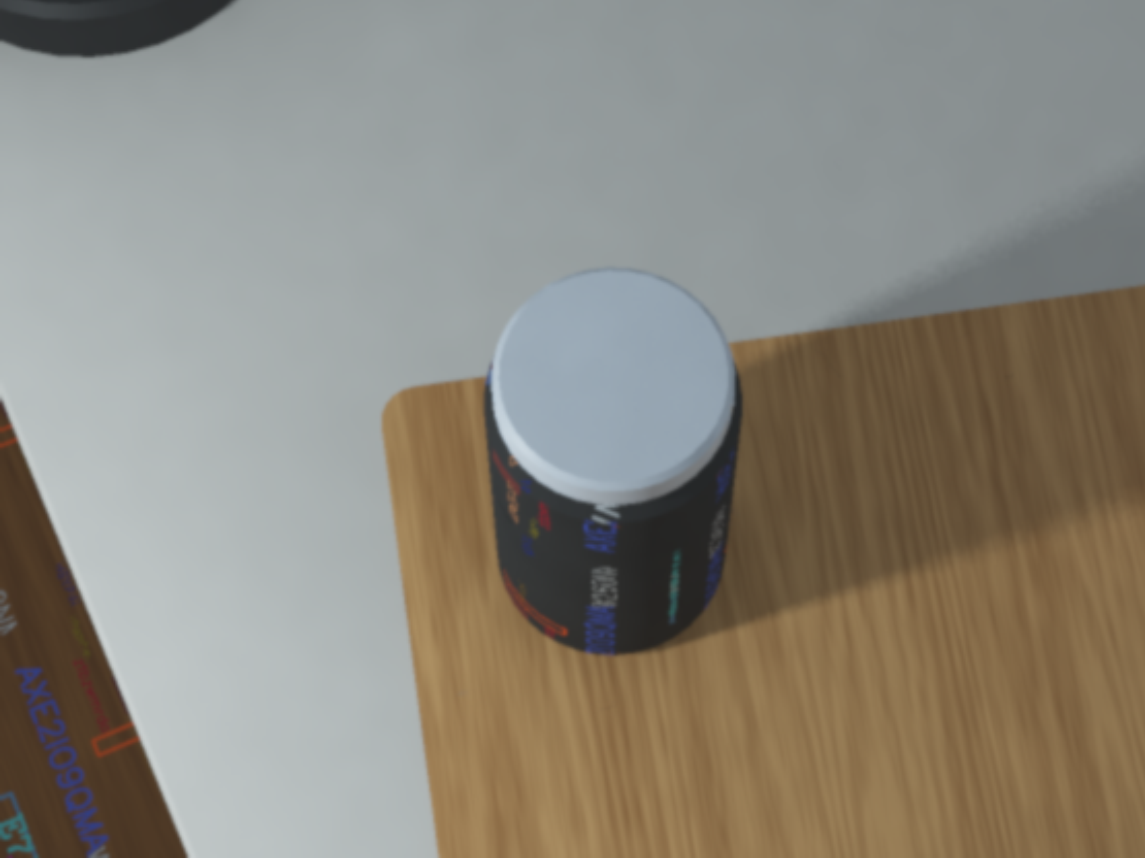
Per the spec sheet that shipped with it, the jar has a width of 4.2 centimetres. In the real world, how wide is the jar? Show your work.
Physical span = 4.2 cm, as given
So the width is 4.2 cm.
